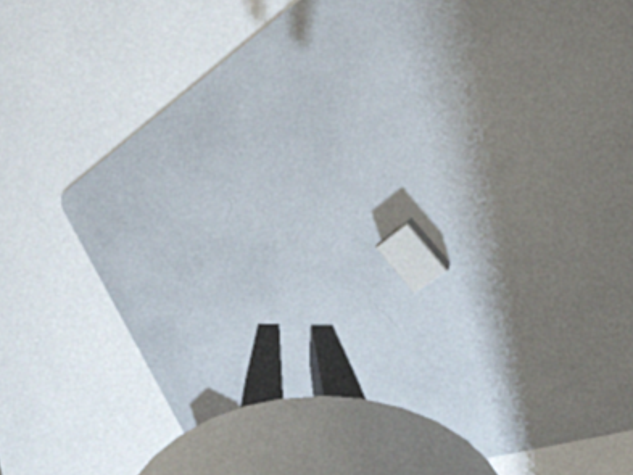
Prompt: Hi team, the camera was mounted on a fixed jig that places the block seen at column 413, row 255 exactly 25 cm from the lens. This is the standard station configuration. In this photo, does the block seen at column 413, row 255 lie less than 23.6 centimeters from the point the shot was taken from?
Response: no

